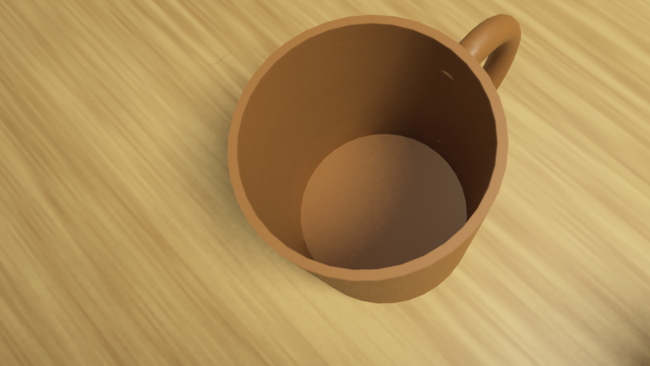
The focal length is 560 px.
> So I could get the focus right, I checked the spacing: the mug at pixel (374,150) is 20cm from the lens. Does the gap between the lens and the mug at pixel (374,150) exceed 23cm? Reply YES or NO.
NO
